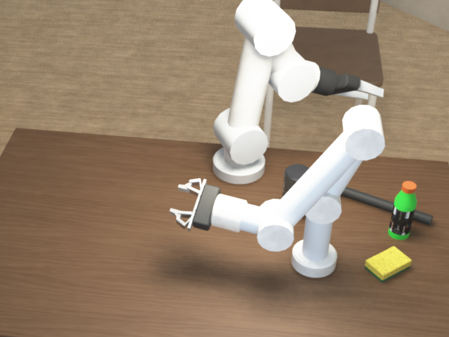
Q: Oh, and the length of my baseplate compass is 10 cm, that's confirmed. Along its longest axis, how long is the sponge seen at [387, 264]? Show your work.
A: Distance from the camera ≈ 171.6 cm
Endpoints: (370, 273), (405, 255)
Size in pixels = √((405 - 370)² + (273 - 255)²) = 39 px
Focal length ≈ 780 px
Physical size = distance from the camera × size in pixels / focal length = 171.6 × 39 / 780 = 8.6 cm
